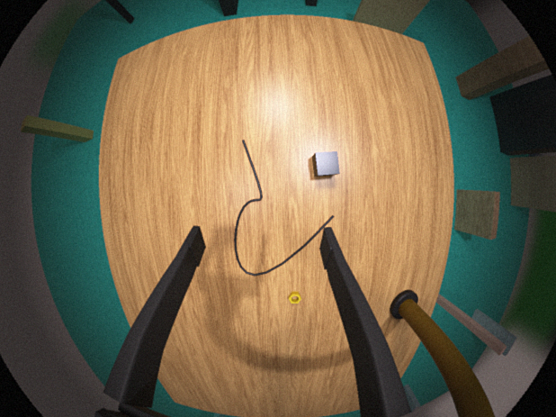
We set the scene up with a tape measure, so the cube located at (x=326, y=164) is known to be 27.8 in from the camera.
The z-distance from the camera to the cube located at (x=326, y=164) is 27.8 in.
